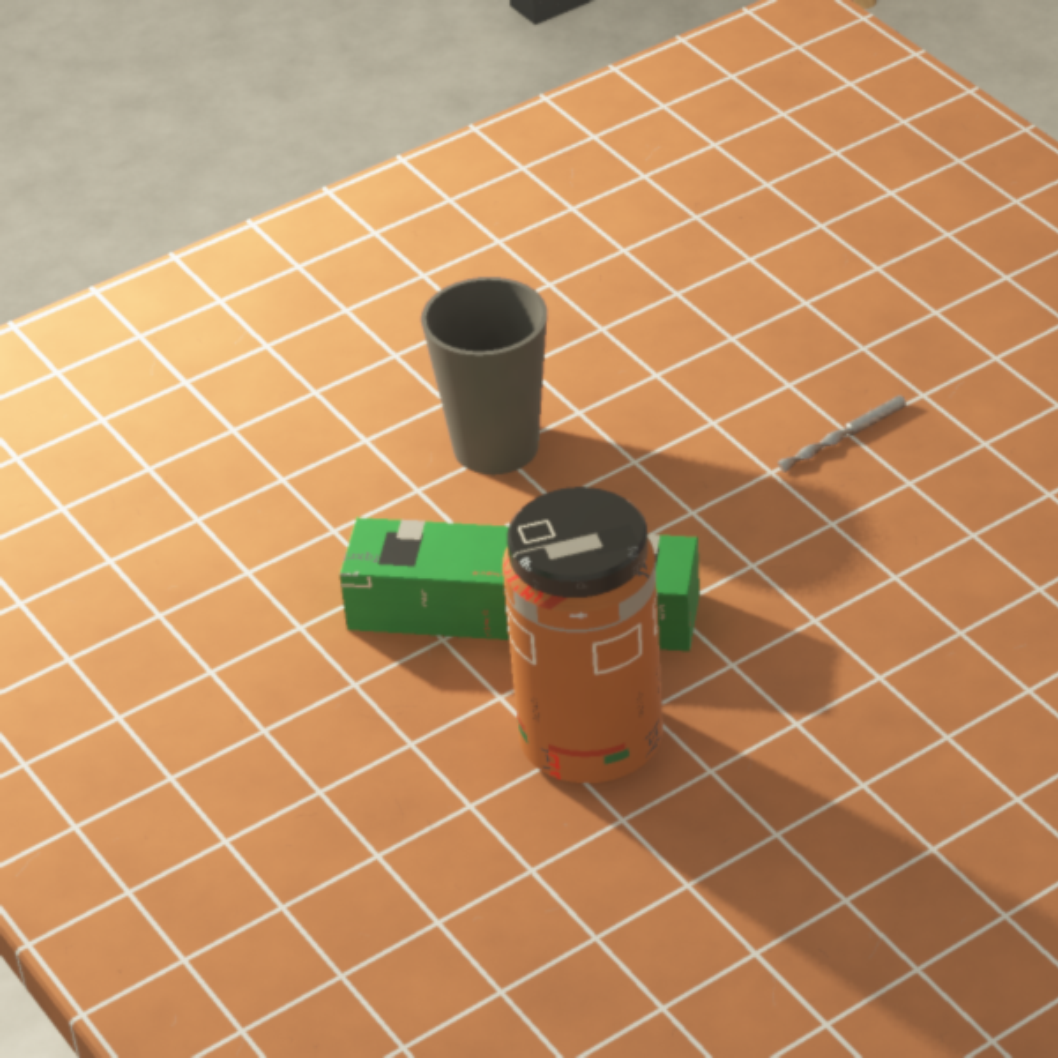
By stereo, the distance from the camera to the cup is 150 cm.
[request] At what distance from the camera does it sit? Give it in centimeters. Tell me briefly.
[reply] The stated value is 150 cm.
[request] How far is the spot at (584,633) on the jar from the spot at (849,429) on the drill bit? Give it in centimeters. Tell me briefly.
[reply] 28 cm
